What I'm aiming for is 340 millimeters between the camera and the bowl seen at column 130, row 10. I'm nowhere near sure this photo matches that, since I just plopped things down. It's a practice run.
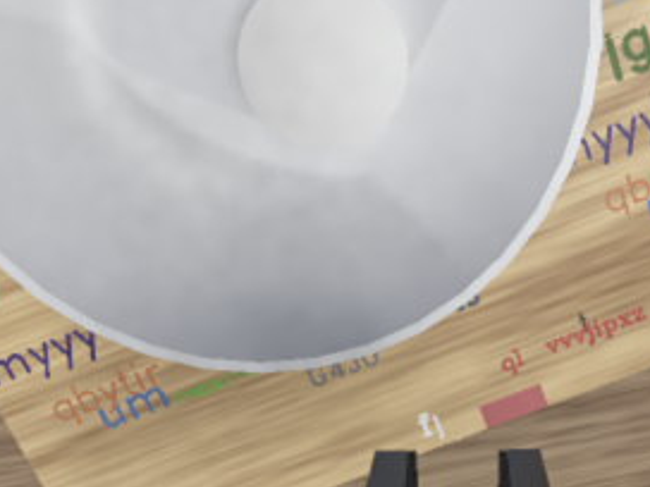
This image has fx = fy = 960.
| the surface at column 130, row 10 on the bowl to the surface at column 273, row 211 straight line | 65 millimeters. |
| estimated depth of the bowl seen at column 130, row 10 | 281 millimeters. |
